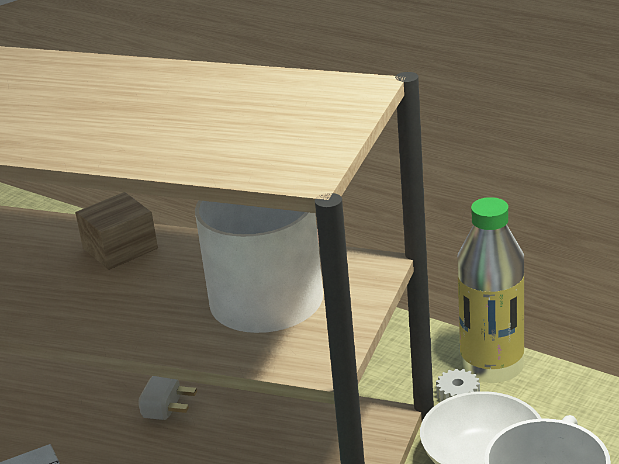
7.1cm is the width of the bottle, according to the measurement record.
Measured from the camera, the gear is 146.3cm away.
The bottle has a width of 7.1cm.
